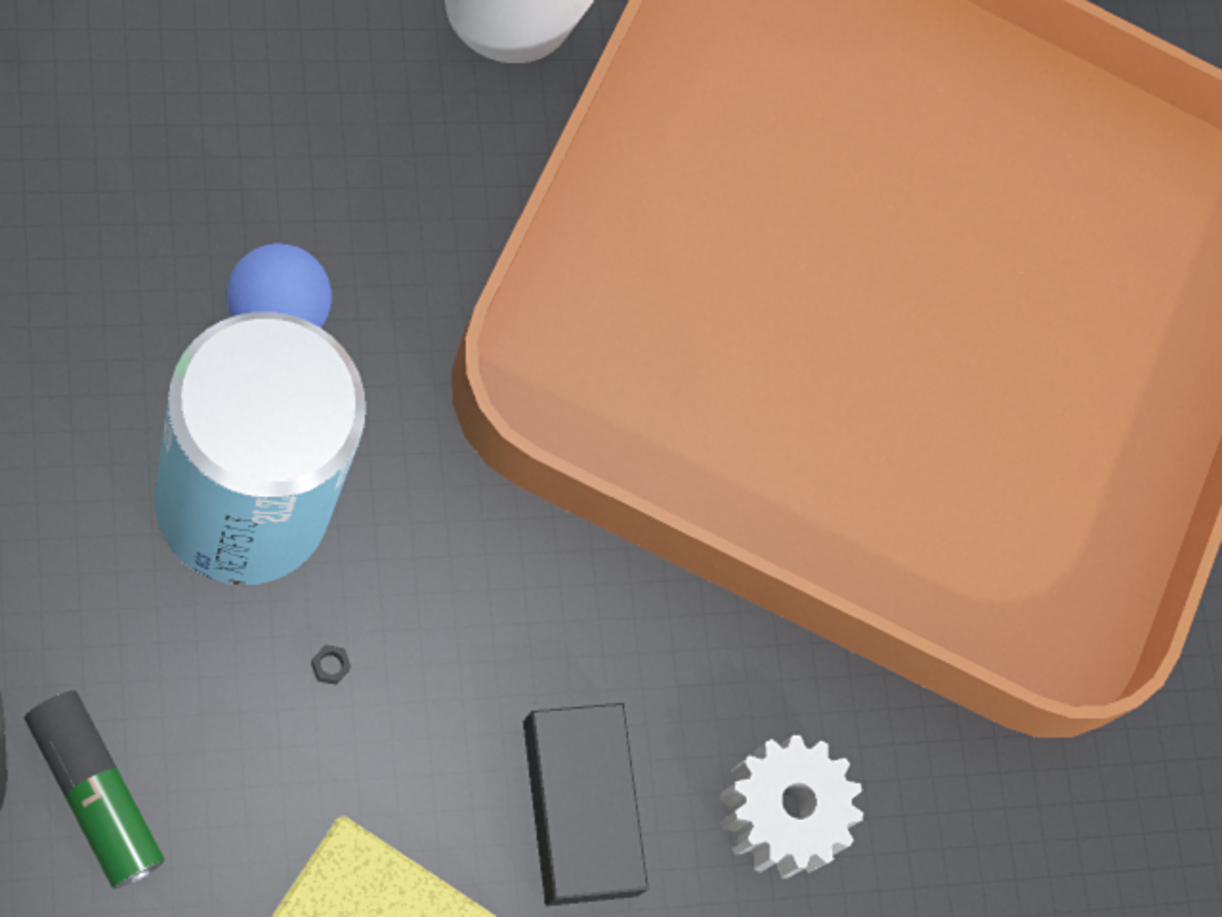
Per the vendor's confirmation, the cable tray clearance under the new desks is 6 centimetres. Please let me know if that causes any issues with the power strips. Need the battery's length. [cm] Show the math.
Depth ≈ 91.3 cm
Edges: (47, 699), (140, 877)
Span in pixels = sqrt((140 - 47)^2 + (877 - 699)^2) = 201 px
Focal length ≈ 2570 px
True span = depth * span in pixels / focal length = 91.3 * 201 / 2570 = 7.1 cm
